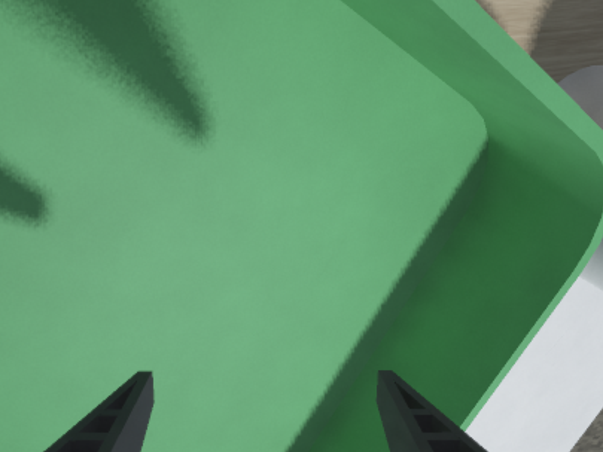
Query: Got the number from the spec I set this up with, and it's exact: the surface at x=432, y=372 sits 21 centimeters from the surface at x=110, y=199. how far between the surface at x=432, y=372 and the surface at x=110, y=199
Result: 21 centimeters
